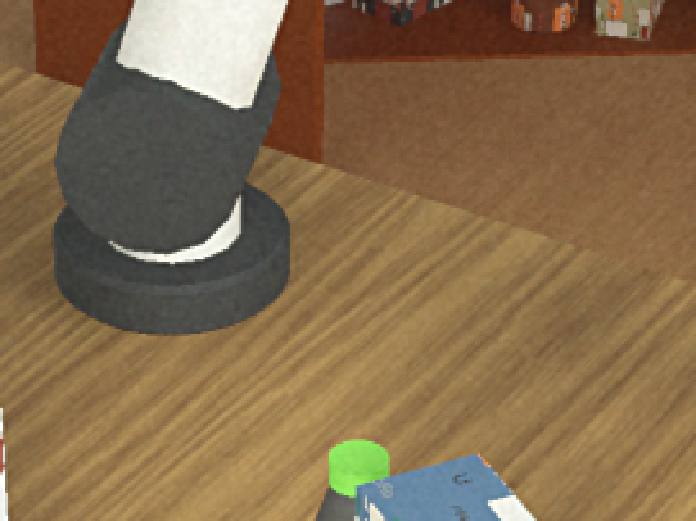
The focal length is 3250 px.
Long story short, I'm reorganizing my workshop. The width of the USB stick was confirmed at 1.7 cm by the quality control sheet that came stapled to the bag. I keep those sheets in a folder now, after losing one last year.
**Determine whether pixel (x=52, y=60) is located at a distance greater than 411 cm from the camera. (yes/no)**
No.

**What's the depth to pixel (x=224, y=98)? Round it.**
It's 188 cm away.

